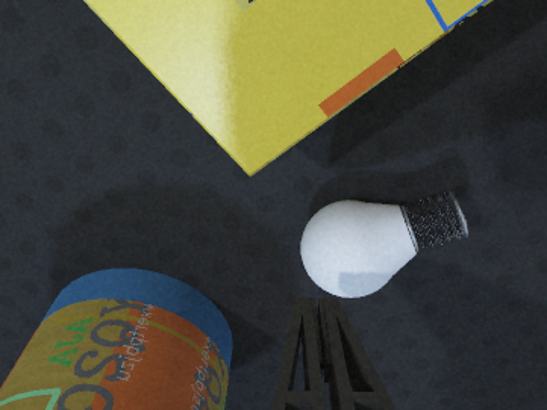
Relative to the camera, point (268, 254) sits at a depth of 0.151 metres.
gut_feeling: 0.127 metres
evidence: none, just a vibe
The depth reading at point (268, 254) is 0.151 metres.
